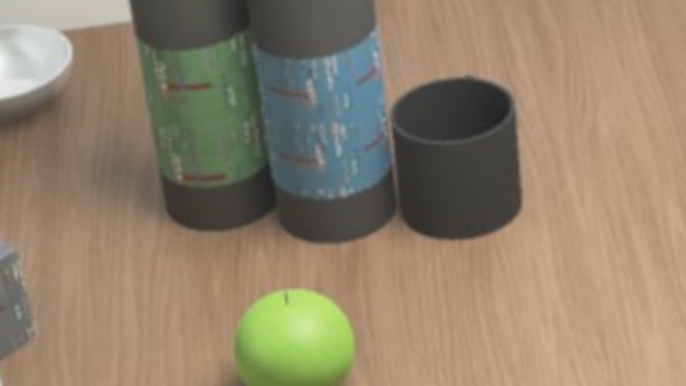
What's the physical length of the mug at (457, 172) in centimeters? 12 cm.
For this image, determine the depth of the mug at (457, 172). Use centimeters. 172 cm.
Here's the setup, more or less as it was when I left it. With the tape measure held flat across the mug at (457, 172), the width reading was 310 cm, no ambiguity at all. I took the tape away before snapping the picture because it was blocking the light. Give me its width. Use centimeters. It looks closer to 8 cm, so I'd double-check that 310 cm.
